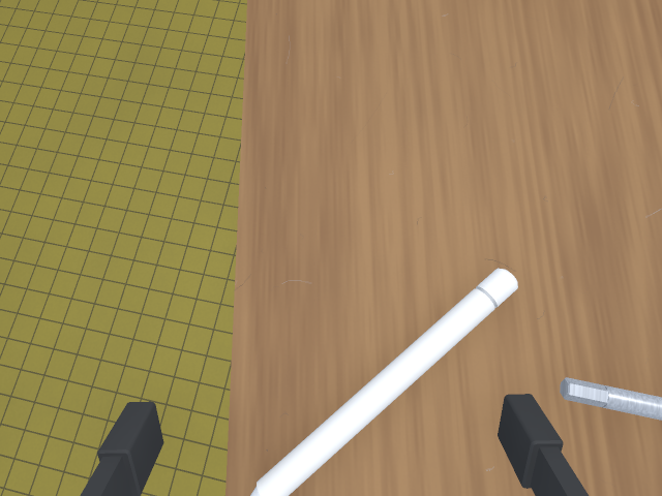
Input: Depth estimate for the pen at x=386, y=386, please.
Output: Roughly 116 mm.
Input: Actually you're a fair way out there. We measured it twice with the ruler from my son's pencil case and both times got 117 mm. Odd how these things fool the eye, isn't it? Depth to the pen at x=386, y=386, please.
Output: 117 mm.
